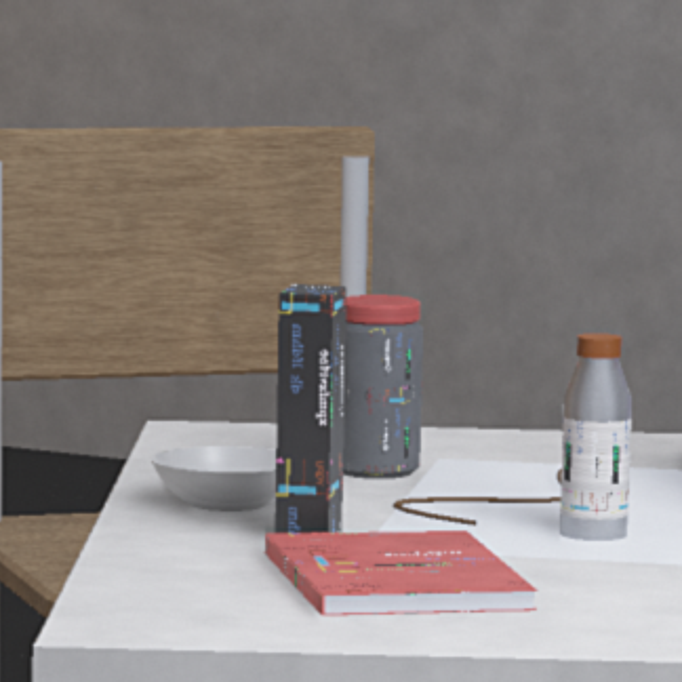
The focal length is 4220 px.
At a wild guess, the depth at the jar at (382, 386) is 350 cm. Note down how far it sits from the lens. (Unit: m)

About 3.06 meters

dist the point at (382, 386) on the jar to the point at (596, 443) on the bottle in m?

About 0.26 meters

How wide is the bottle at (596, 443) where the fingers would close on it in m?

About 0.05 meters

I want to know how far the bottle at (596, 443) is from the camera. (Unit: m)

About 2.85 meters

